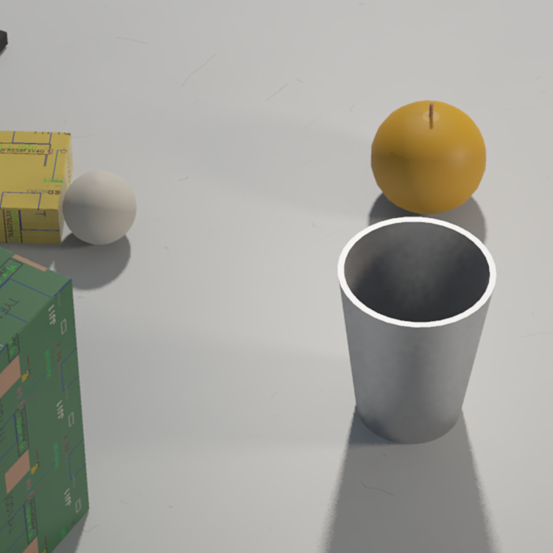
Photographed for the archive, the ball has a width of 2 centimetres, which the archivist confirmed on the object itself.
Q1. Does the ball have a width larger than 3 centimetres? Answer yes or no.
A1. no

